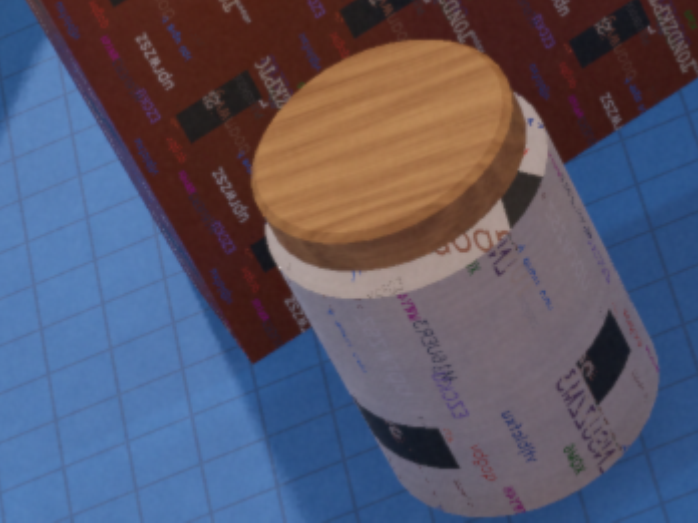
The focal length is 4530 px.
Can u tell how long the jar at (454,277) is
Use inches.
5.2 inches
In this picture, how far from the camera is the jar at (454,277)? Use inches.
45.8 inches
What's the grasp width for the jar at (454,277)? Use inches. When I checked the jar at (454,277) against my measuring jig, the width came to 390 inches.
That 390 inches doesn't fit this picture. I'd estimate 3.1 inches.
